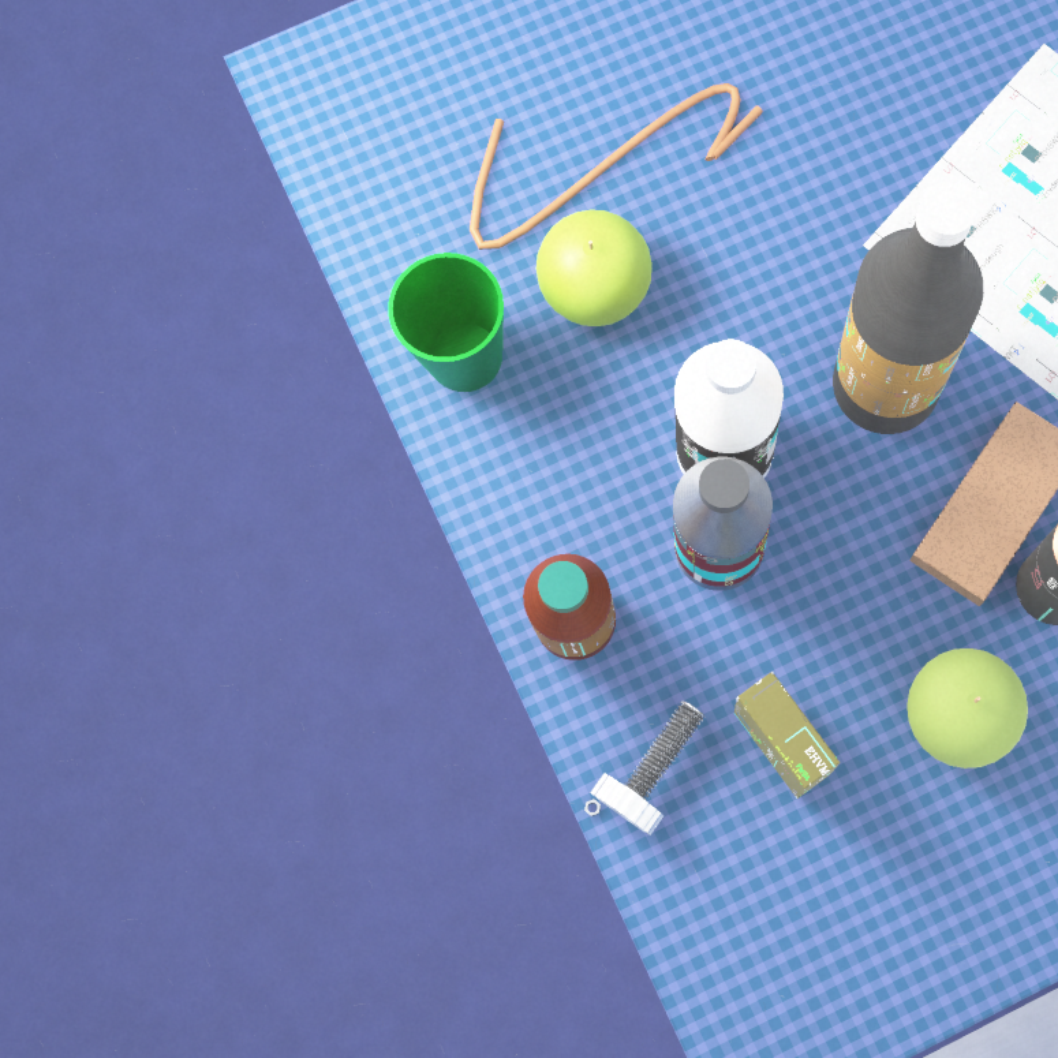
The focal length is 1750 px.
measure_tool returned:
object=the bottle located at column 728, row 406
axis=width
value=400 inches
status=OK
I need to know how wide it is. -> 400 inches can't be right. It looks like about 2.5 inches.
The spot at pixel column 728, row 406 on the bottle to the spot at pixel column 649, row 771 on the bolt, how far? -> 9.8 inches.
